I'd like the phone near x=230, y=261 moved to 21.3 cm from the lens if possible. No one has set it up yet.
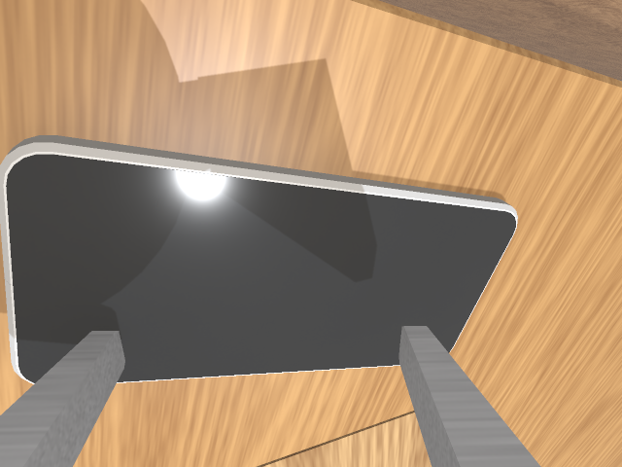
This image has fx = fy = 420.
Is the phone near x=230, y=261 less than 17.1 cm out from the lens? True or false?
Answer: true
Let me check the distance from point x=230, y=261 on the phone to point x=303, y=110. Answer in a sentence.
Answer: I get 4.5 cm.
